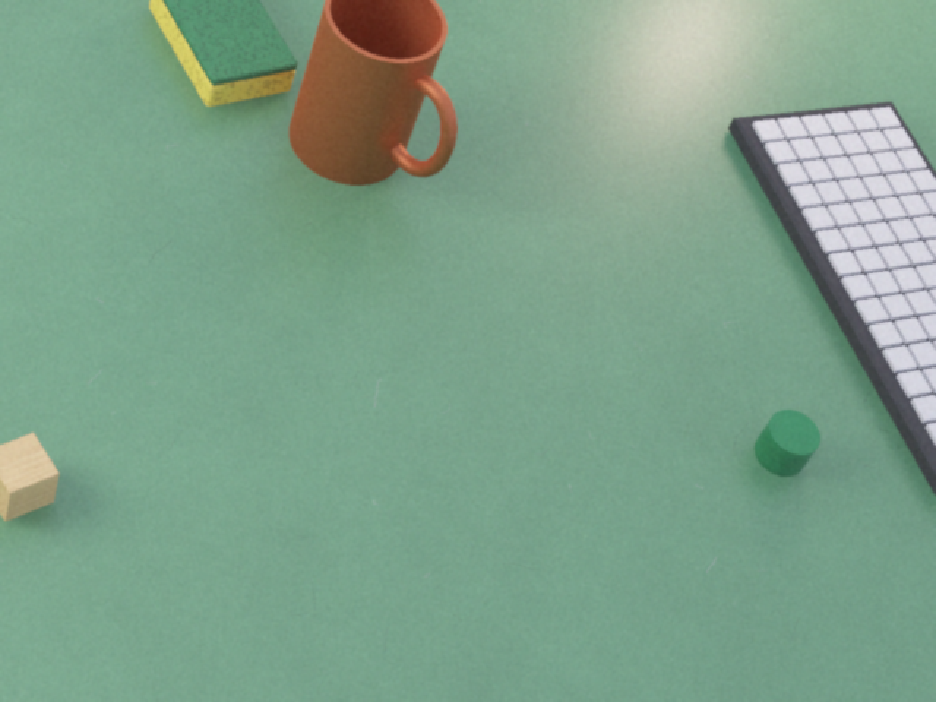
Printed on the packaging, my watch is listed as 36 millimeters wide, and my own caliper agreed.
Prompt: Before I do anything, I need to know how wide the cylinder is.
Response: ~30 millimeters

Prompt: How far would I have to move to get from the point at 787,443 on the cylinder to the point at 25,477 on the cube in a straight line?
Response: ~435 millimeters

